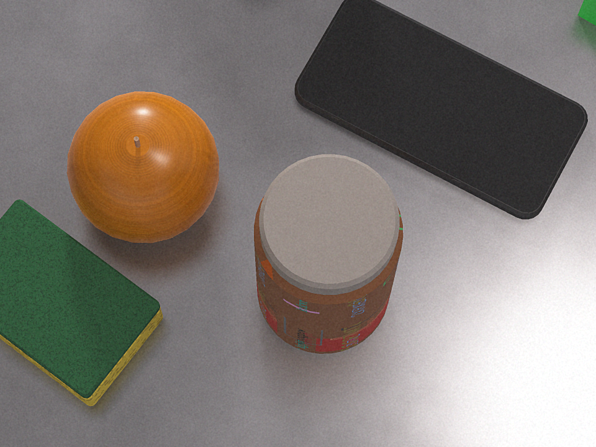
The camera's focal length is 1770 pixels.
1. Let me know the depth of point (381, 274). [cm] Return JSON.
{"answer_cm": 81}
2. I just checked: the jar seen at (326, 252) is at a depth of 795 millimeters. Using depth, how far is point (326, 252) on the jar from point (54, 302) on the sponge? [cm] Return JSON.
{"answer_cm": 17.2}
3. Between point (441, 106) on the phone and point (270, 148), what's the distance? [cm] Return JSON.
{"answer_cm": 9.5}
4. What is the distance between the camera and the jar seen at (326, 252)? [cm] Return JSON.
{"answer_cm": 79.5}
